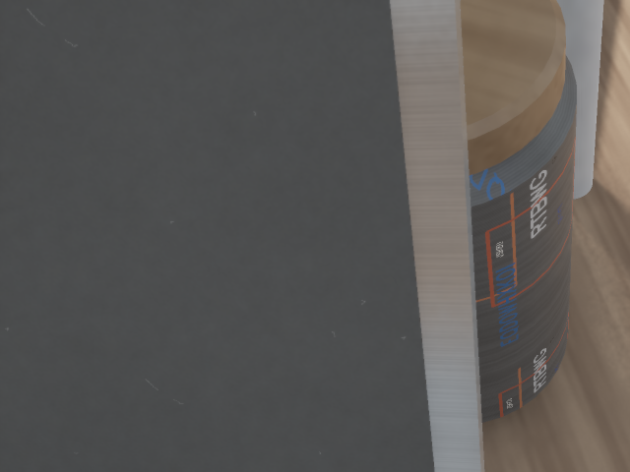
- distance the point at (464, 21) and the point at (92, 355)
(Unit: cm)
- 10.4 cm
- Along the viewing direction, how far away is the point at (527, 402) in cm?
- 29.4 cm
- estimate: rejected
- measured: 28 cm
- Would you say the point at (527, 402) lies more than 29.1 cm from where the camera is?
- no
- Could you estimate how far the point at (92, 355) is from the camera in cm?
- 18.4 cm
